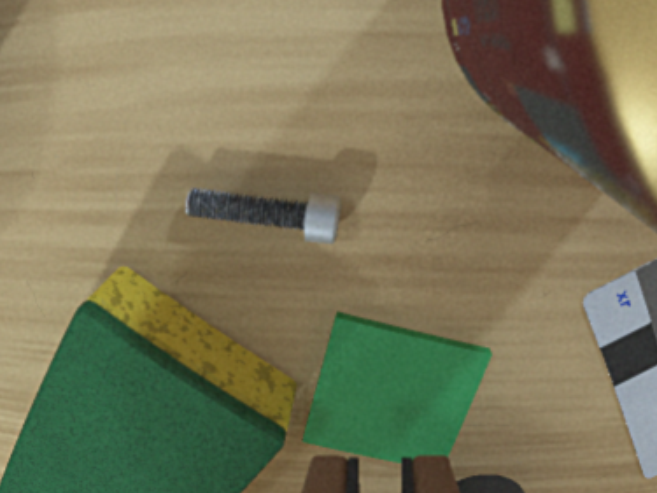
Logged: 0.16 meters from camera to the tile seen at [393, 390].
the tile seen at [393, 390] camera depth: 0.16 meters.
